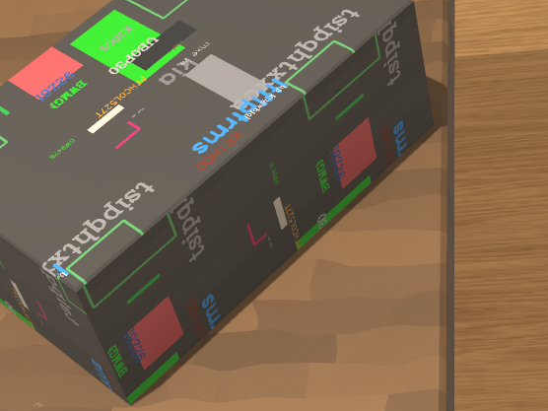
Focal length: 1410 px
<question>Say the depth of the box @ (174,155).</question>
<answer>~44.3 cm</answer>
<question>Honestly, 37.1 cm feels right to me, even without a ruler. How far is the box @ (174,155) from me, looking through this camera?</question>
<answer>~44.3 cm</answer>
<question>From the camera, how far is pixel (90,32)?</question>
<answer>~49.4 cm</answer>
